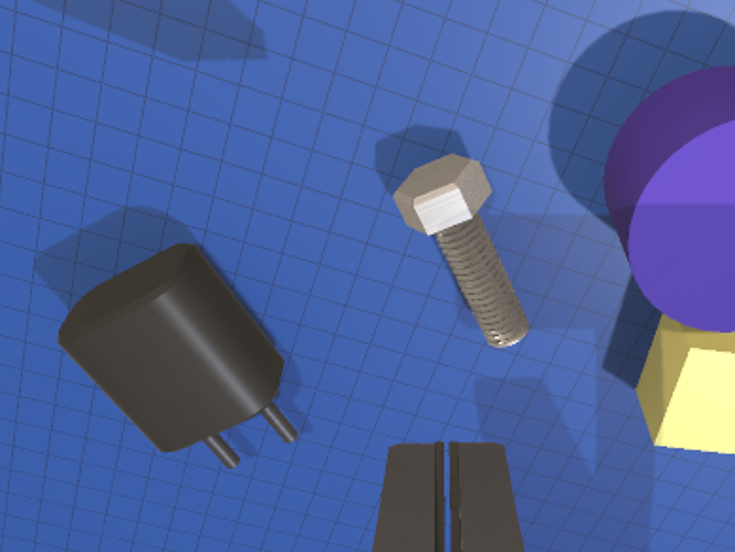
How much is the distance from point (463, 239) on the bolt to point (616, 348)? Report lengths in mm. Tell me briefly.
About 61 millimetres.
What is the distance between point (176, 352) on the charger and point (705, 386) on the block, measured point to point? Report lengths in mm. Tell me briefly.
Just about 128 millimetres.
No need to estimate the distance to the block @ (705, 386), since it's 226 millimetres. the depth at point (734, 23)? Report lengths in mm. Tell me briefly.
It's 204 millimetres away.
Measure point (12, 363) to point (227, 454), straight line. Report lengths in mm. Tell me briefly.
It comes to 68 millimetres.
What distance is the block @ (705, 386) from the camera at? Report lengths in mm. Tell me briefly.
That's given as 226 millimetres.
